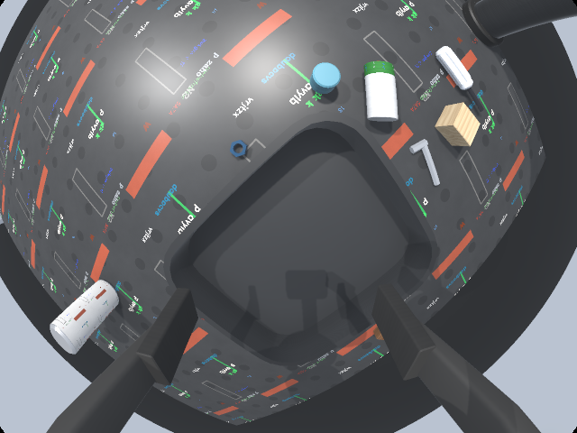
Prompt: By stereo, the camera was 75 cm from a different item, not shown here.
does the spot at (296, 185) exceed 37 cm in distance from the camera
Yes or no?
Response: No

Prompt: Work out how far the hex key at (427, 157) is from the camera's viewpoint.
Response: Around 22 cm

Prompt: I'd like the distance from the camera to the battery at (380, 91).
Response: Around 18 cm

